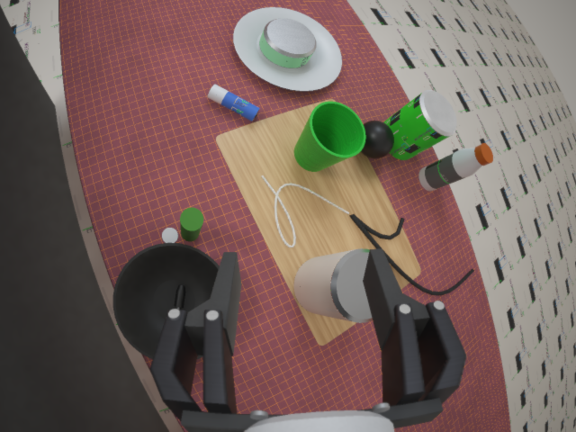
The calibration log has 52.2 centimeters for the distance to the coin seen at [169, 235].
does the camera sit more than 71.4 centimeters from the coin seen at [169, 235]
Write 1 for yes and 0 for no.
0

